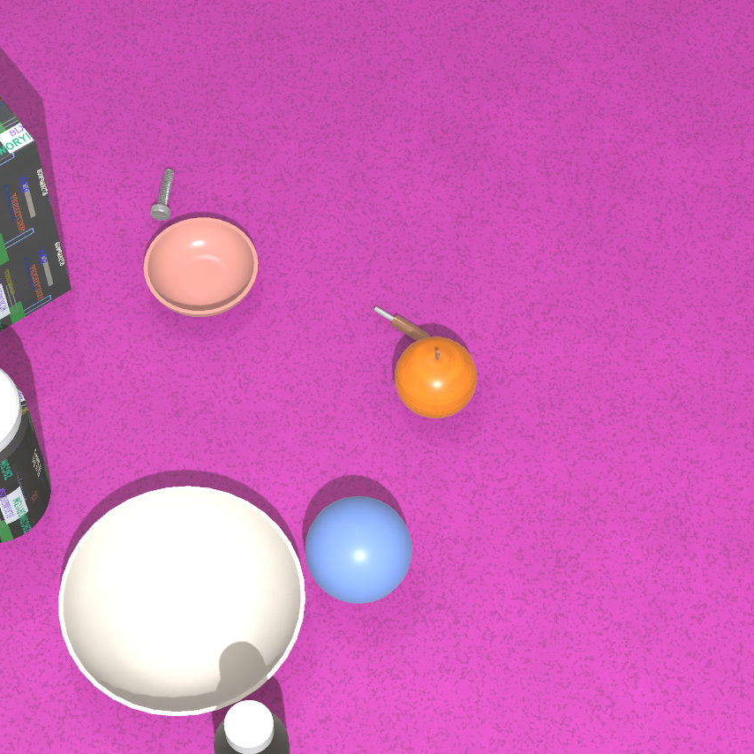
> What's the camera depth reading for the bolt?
Measured from the camera, the bolt is 1.46 m away.
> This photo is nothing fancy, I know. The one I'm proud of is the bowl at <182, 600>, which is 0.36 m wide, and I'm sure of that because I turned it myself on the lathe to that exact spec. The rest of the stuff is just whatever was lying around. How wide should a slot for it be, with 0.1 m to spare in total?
That would be 0.46 m.
